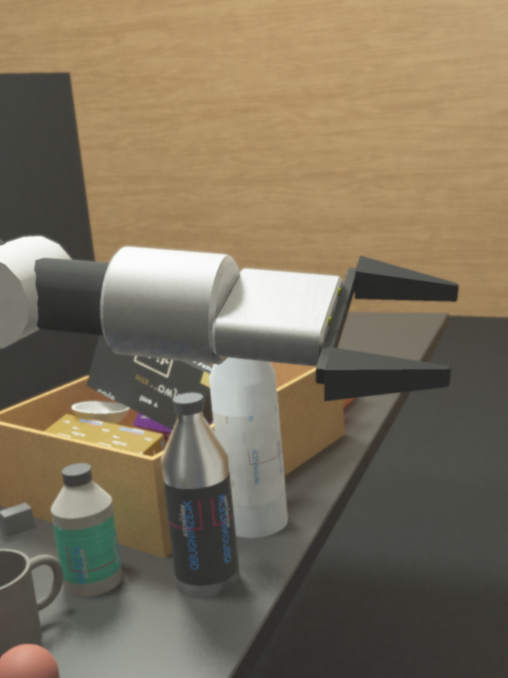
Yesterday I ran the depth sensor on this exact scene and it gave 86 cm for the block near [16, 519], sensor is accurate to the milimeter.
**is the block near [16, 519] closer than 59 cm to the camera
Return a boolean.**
false

